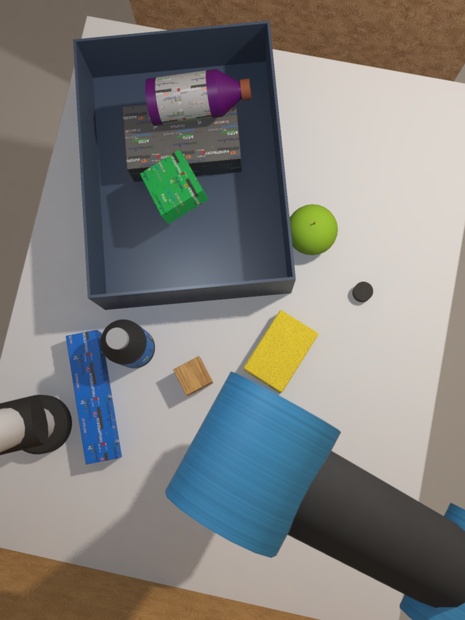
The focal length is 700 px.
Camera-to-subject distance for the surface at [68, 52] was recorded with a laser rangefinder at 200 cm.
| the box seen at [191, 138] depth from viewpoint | 98.3 cm |
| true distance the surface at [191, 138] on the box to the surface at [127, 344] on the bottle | 31.2 cm |
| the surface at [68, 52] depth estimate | 200 cm |
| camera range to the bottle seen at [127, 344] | 88.2 cm |
